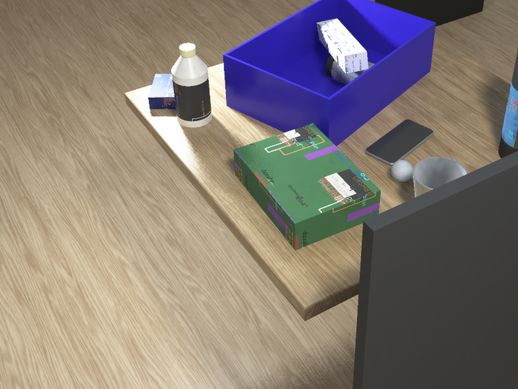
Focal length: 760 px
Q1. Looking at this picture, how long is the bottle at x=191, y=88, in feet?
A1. Looks like 0.6 feet.

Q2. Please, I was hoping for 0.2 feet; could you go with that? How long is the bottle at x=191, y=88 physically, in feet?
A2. Around 0.6 feet long.

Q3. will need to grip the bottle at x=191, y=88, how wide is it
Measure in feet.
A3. Somewhere near 0.2 feet.

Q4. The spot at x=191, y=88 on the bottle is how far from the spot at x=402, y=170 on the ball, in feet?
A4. It's about 1.4 feet.

